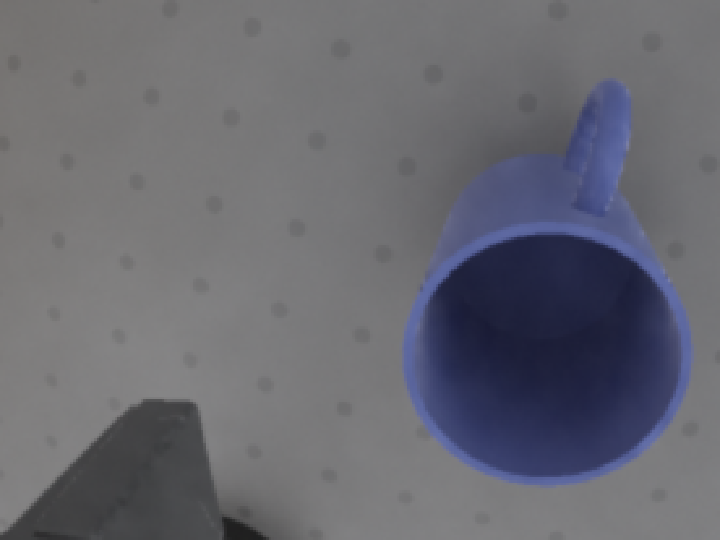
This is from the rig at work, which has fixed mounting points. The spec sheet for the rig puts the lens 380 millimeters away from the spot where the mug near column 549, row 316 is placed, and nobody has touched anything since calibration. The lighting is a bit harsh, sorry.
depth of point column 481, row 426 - 290 millimeters
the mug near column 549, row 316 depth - 380 millimeters
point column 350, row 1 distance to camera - 357 millimeters
